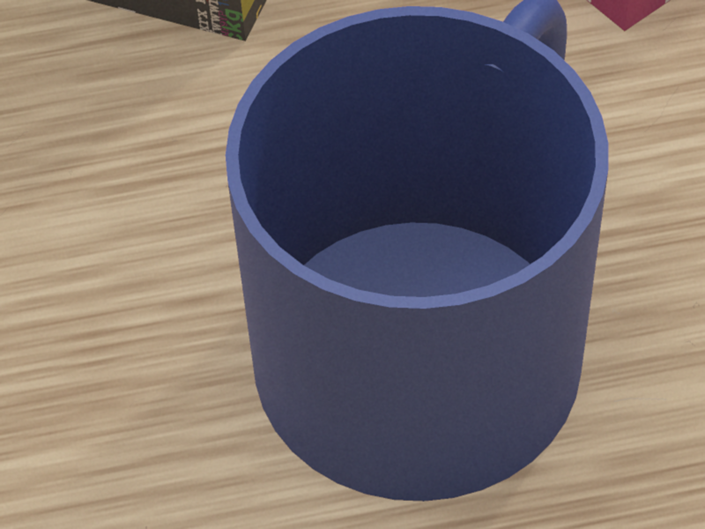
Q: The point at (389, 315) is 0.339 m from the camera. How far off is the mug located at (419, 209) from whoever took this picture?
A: 0.429 m from the camera.
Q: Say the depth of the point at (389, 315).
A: Based on your figure, 0.339 m.
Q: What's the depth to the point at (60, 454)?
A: It's 0.405 m away.
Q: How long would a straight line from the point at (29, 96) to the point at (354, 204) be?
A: It comes to 0.092 m.
